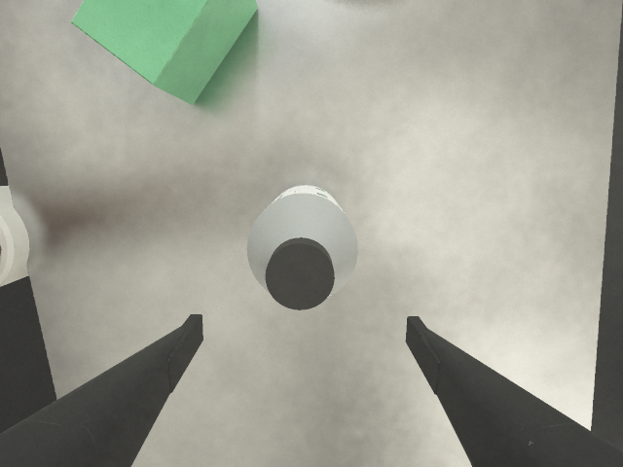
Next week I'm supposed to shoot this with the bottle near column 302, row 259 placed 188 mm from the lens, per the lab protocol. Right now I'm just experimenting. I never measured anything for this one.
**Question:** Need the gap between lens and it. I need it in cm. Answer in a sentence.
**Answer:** It's 15.6 cm away.

